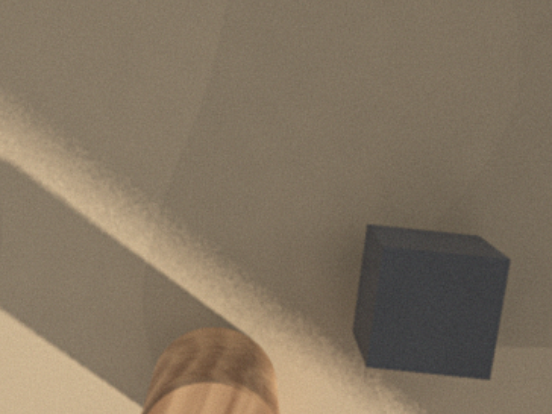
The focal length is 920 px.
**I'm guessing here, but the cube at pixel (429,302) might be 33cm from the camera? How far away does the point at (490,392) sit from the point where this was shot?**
Around 18.1cm.

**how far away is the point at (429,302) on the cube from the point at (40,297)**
Around 7.4cm.

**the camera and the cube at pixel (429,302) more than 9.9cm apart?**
Yep.

